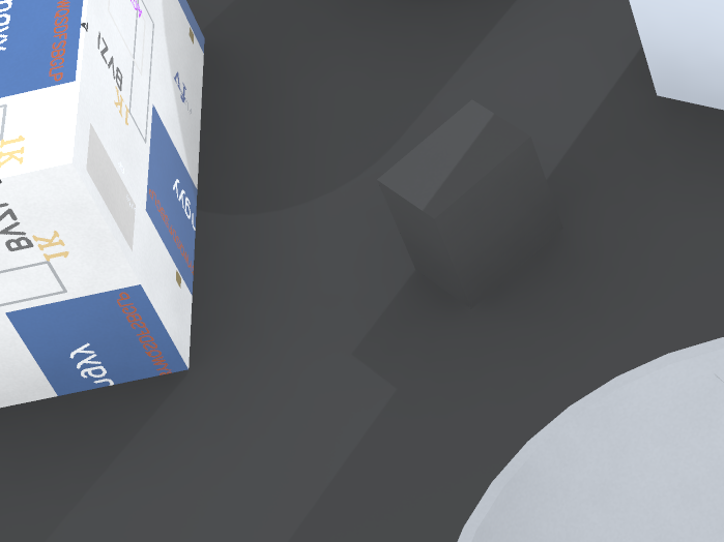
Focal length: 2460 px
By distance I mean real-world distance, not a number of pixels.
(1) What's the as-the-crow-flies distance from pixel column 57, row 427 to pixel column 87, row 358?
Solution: Roughly 2 cm.
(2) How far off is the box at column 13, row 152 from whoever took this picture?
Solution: Roughly 56.5 cm.
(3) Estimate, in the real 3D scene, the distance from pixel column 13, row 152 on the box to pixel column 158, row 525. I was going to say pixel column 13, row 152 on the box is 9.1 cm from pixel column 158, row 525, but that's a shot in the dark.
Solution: Roughly 9.5 cm.
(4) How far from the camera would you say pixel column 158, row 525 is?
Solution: Roughly 58.4 cm.
